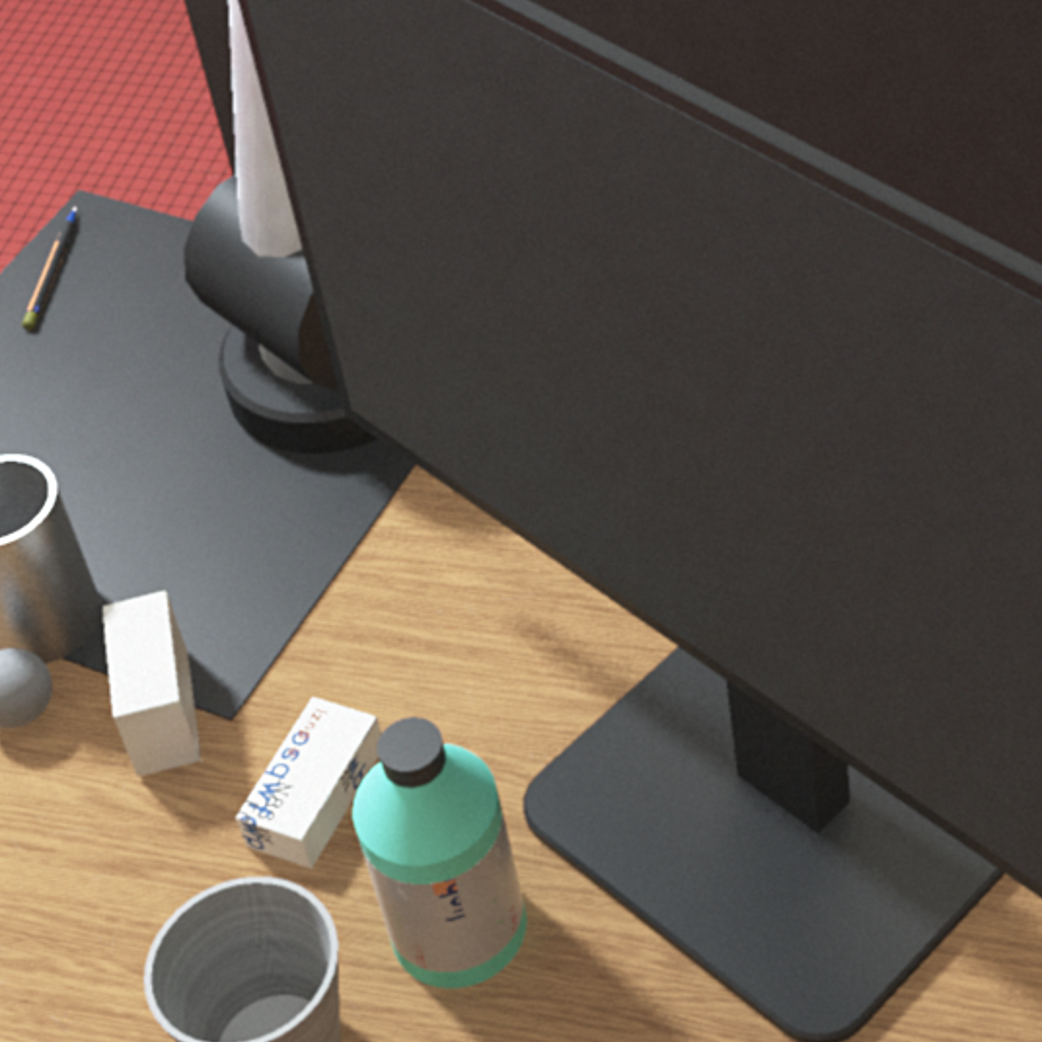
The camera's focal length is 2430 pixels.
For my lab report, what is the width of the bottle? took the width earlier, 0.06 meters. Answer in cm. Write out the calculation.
Physical span ~ 6.0 cm, as given
No estimate is needed, so the answer is 6.0 cm.
